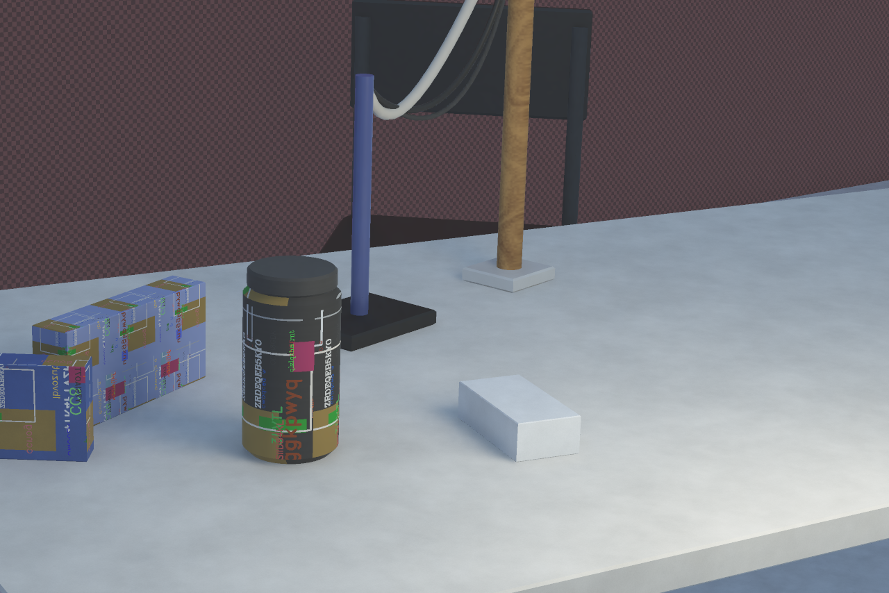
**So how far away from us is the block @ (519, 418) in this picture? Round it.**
Somewhere near 145 centimetres.

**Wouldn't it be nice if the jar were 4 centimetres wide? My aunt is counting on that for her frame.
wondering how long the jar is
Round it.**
16 centimetres, roughly.

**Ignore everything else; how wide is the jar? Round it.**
Around 7 centimetres, I'd say.

